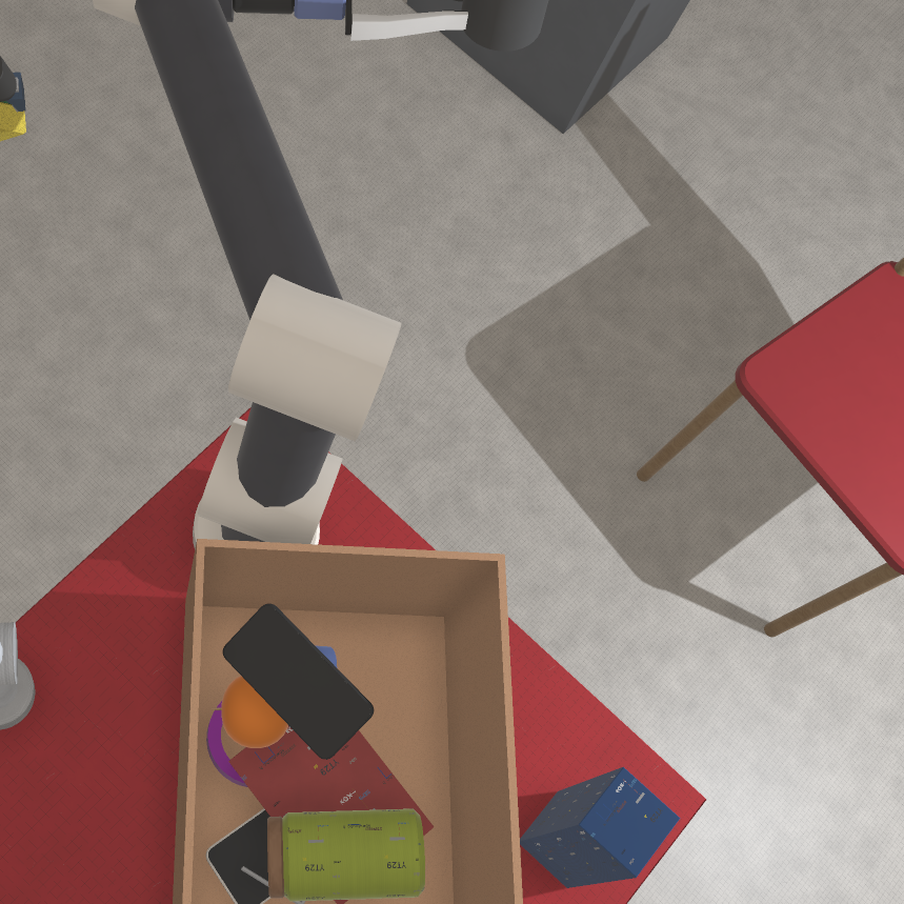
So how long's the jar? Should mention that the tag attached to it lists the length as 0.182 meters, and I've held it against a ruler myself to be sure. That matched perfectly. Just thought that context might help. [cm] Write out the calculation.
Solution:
Actual size: about 18.2 cm (as stated)
No estimate is needed, so the answer is 18.2 cm.
